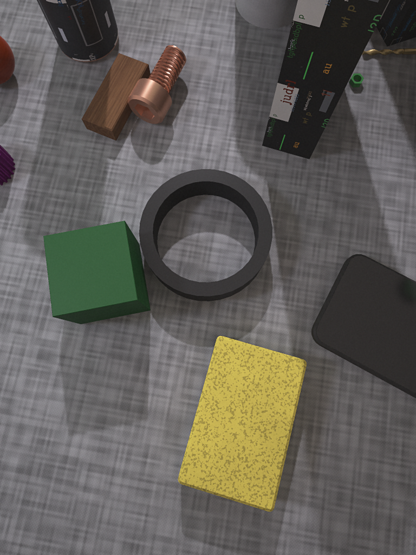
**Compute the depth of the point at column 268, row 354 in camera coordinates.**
Approx. 25.2 centimeters.

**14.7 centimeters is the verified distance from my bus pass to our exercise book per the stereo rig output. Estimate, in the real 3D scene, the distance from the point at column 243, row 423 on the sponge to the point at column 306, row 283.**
Approx. 11.2 centimeters.

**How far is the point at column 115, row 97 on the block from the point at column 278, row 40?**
Approx. 15.3 centimeters.

